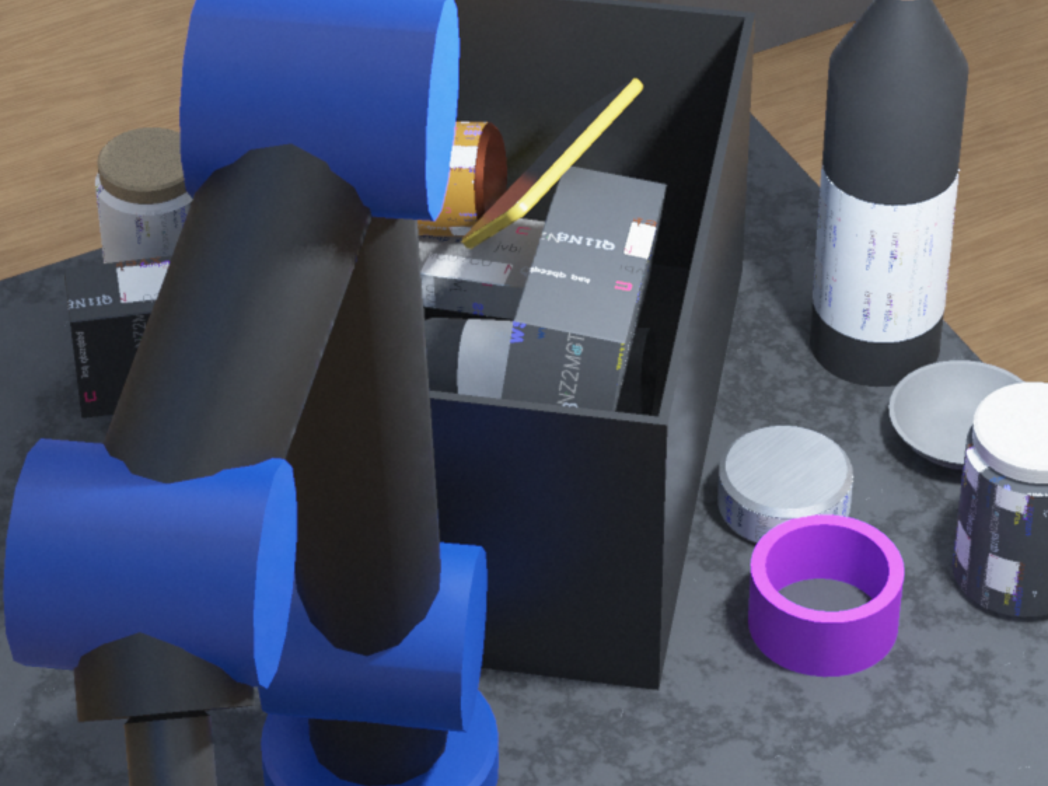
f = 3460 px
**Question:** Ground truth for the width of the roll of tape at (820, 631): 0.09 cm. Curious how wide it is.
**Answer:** About 0.09m, going by the photo. Is 0.09 cm a typo?

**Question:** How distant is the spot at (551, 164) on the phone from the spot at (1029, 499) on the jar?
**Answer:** Close to 0.36m.

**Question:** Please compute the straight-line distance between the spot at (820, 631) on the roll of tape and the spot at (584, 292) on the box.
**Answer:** It's about 0.25m.

